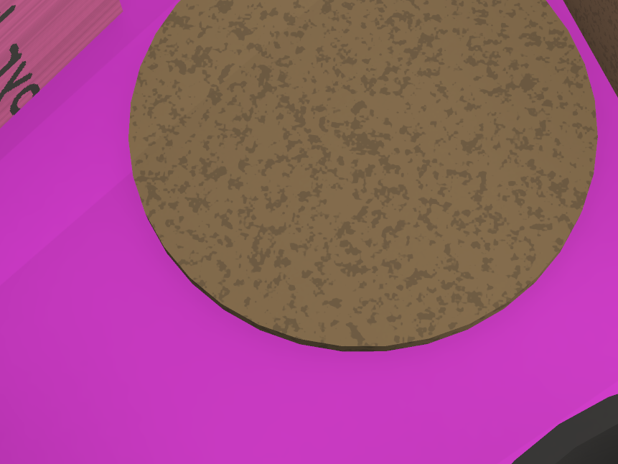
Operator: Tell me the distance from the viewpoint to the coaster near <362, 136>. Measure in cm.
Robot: Estimated at 25.8 cm.
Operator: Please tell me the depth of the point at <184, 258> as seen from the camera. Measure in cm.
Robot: Close to 25 cm.
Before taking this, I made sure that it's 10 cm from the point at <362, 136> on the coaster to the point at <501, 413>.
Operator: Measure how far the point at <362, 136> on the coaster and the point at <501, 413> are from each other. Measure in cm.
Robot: I get 10 cm.
